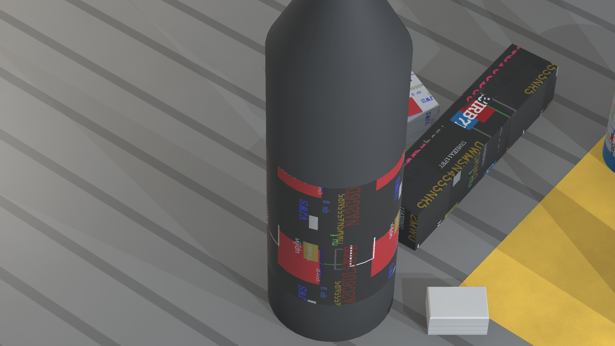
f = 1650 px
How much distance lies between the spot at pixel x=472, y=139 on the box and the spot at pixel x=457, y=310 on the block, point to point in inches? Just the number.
5.7
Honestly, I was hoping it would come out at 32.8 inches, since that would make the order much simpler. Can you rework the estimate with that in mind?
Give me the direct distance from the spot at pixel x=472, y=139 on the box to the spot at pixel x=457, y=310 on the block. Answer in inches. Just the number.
5.7
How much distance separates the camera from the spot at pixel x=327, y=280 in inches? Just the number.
42.1
